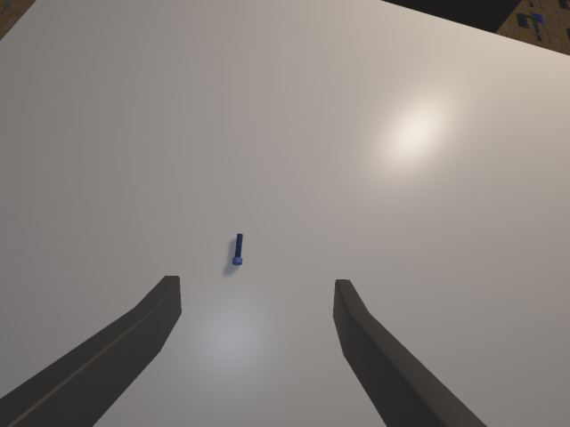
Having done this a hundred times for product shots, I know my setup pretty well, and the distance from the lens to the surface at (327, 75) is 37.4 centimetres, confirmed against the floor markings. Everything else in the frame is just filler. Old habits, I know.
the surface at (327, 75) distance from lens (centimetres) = 37.4
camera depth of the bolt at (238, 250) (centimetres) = 26.5
